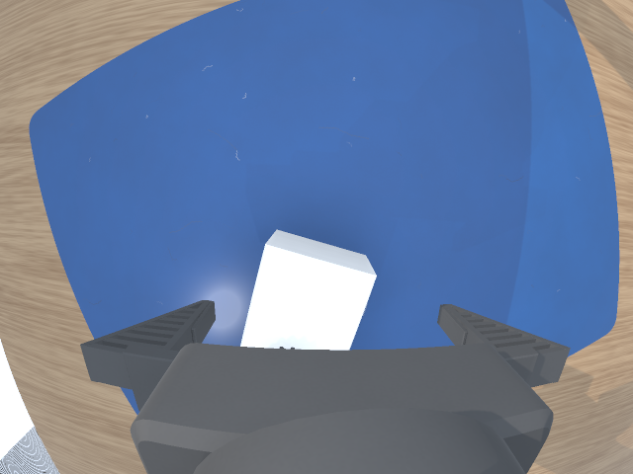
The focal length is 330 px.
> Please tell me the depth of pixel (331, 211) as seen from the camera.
About 18.8 cm.
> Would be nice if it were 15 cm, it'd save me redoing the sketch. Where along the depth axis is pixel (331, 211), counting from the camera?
About 18.8 cm.
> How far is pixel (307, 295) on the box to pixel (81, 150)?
About 18.2 cm.
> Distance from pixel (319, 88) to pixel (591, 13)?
About 24 cm.
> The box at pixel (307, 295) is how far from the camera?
About 15.4 cm.
